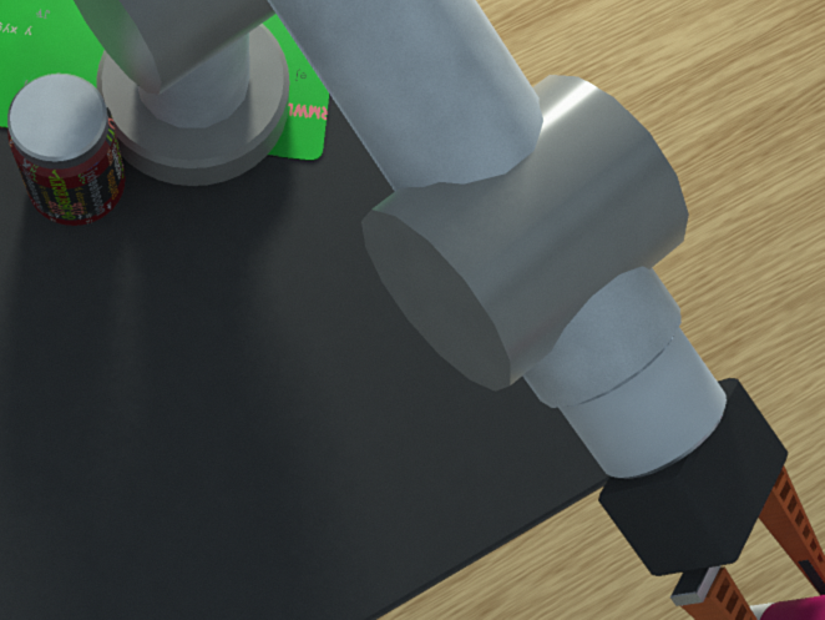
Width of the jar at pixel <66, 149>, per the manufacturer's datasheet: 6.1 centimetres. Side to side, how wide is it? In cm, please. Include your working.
Physical span ~ 6.1 cm (given)
No estimate is needed, so the answer is 6.1 cm.
